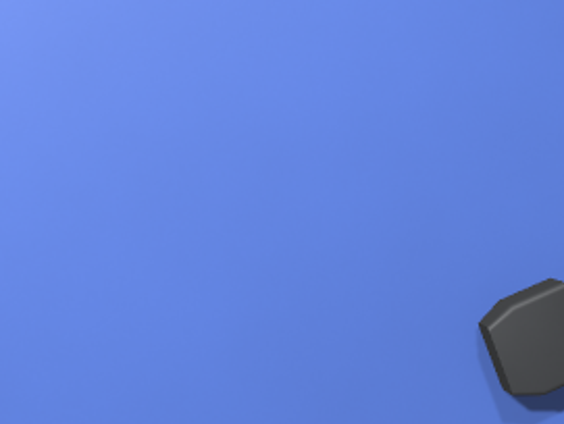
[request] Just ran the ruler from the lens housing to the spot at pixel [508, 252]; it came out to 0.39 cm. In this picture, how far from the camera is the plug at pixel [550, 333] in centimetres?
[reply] approximately 20 cm
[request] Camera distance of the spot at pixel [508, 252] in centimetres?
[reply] Roughly 20.8 cm. The 0.39 cm figure must have the wrong number or unit.
